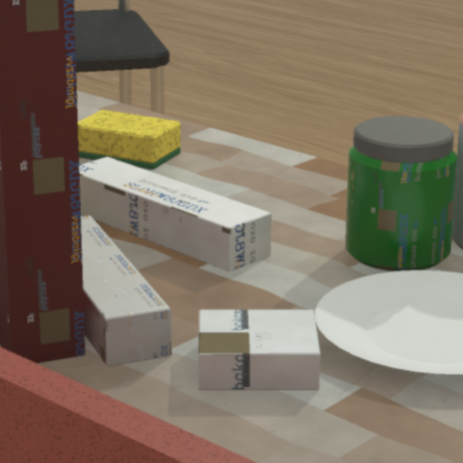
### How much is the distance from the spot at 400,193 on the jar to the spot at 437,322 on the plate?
4.6 inches.

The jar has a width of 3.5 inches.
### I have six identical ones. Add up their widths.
21 inches.

